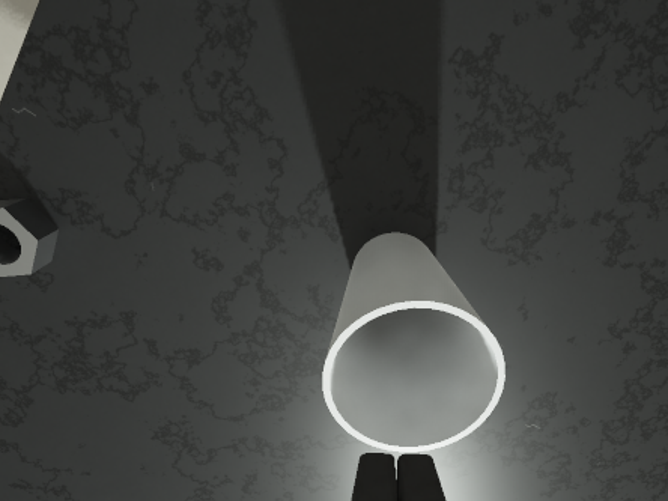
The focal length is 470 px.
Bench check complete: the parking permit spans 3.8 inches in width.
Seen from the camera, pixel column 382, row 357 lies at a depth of 10 inches.
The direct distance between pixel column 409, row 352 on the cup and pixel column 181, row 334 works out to 6.1 inches.
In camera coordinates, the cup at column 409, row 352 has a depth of 10.1 inches.
